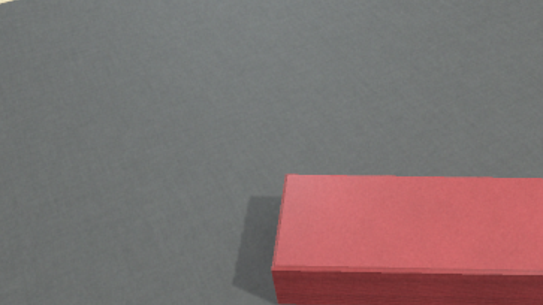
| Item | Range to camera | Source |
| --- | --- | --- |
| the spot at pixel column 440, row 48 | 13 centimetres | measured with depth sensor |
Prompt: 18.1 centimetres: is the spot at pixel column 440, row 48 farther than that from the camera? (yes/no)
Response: no

